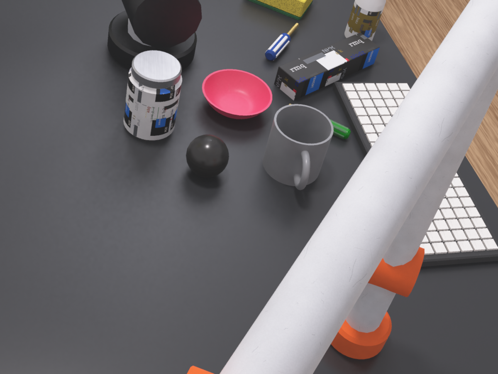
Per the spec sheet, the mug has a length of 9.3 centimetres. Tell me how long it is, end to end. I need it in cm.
9.3 centimetres.
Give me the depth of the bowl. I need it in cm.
103.7 centimetres.
